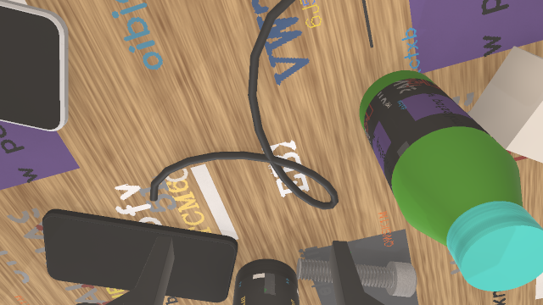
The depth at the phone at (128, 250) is 29.2cm.
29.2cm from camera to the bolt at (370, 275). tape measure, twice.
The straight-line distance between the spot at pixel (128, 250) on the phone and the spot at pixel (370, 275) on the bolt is 18cm.
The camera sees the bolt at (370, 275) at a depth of 29.2cm.
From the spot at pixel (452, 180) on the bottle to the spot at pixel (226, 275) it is 20.6cm.
